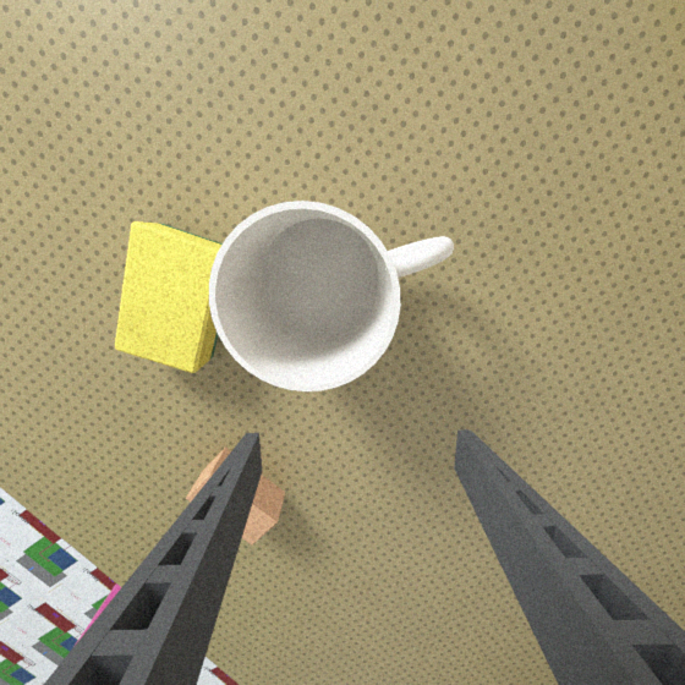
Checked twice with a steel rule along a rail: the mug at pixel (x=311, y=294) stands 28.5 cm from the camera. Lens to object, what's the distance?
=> That's 28.5 cm.
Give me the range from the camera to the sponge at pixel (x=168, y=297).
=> The depth is 25.3 cm.
